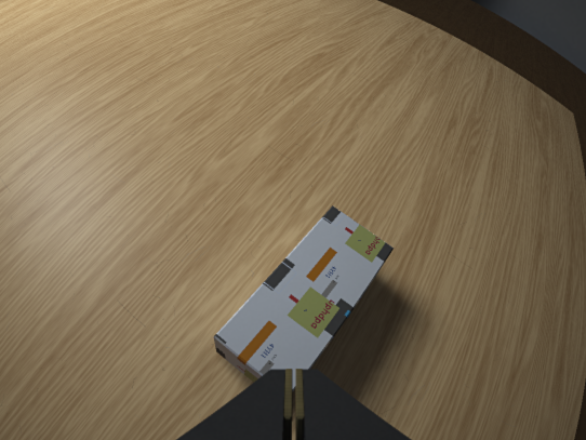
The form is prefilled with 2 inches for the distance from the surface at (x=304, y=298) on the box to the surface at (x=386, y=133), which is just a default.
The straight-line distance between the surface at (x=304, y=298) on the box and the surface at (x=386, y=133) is 7 inches.
